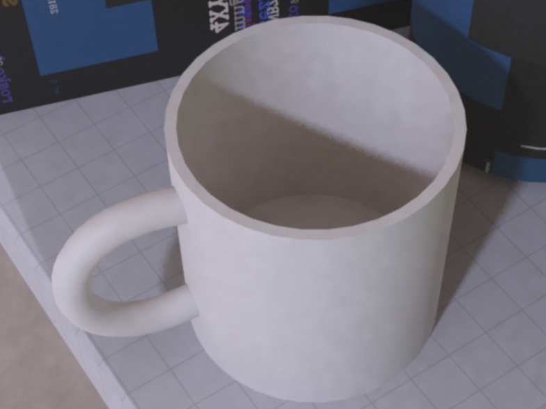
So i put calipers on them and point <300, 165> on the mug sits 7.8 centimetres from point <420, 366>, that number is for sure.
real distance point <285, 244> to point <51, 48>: 16.1 centimetres
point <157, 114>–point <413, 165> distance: 11.3 centimetres
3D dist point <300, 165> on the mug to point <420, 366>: 7.8 centimetres
